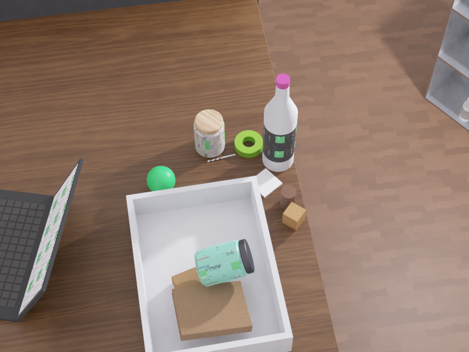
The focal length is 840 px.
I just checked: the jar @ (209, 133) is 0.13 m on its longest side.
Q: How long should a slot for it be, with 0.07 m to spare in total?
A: 0.2 m
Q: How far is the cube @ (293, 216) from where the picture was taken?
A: approximately 2.07 m
